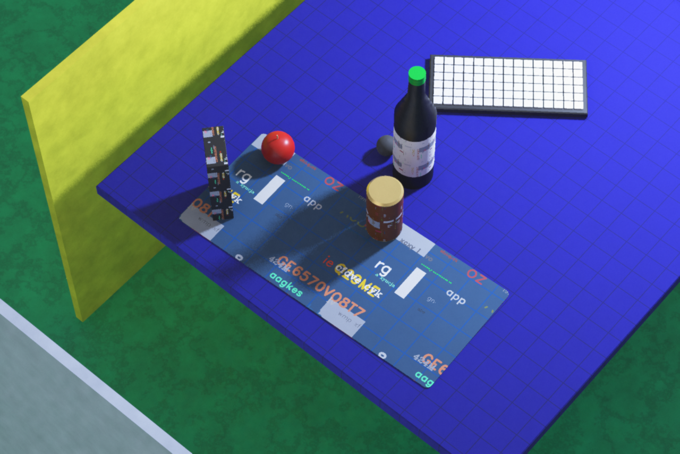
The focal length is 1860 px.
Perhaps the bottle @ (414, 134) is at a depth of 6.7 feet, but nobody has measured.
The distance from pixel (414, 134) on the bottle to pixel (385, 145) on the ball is 0.5 feet.
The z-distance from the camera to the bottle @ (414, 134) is 10.8 feet.
